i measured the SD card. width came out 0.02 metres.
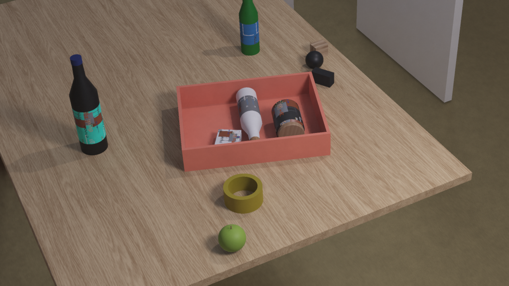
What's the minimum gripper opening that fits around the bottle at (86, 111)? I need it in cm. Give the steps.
Distance from the camera ≈ 231.5 cm
Opposite edges: (71, 107), (99, 101)
Apparent span = √((99 − 71)² + (107 − 101)²) = 29 px
Focal length ≈ 860 px
Physical span = distance from the camera × apparent span ÷ focal length = 231.5 × 29 ÷ 860 = 7.8 cm
